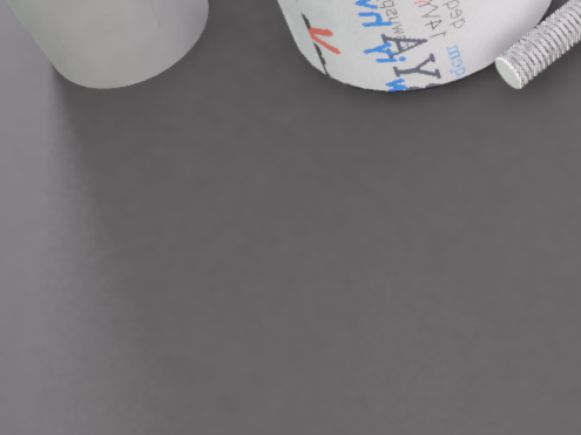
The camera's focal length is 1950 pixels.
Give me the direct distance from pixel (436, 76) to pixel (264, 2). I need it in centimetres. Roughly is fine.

around 7cm

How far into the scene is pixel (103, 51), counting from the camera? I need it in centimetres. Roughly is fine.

around 52cm

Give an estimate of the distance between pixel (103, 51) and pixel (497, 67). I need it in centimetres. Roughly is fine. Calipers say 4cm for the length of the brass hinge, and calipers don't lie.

around 11cm

